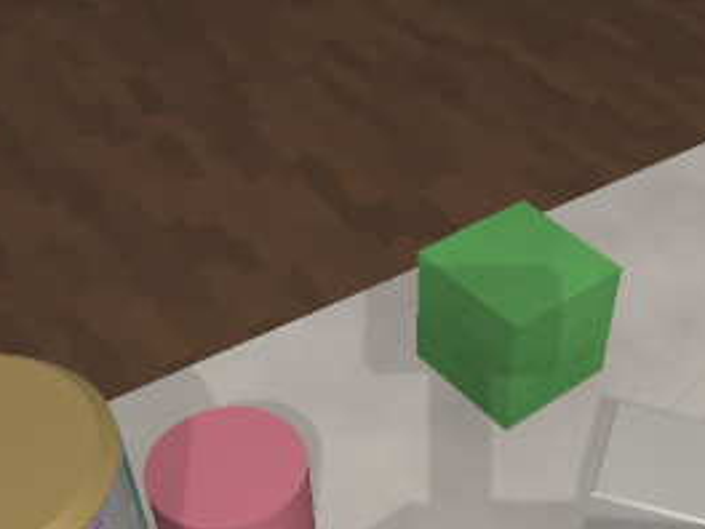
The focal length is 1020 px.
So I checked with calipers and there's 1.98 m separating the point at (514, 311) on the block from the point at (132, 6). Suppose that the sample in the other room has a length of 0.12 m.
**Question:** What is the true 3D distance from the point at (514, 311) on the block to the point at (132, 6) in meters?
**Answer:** 1.98

